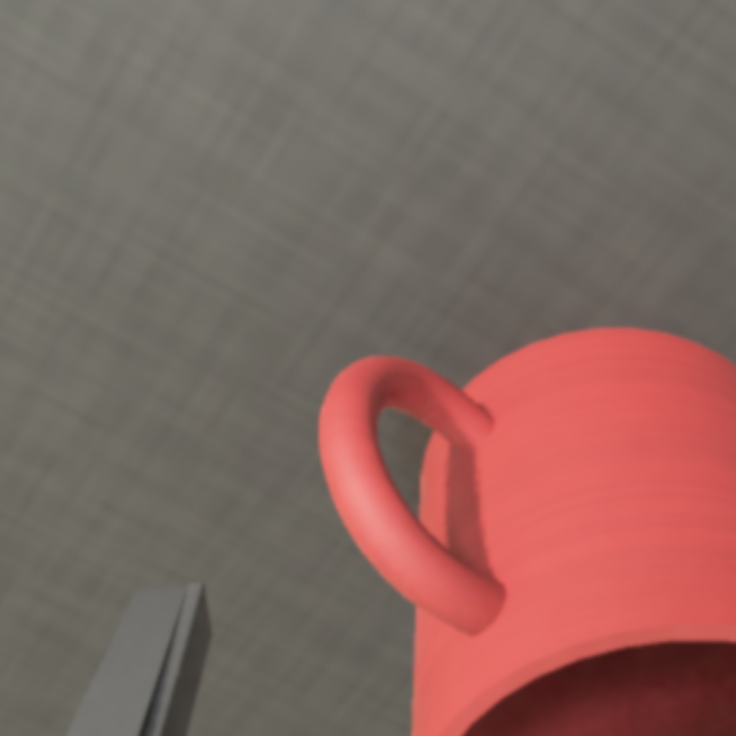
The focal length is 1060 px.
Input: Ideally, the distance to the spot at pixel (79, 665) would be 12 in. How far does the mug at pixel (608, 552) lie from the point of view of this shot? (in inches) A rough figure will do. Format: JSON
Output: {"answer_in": 7}
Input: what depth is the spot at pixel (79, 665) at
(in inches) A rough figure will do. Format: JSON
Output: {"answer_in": 11}
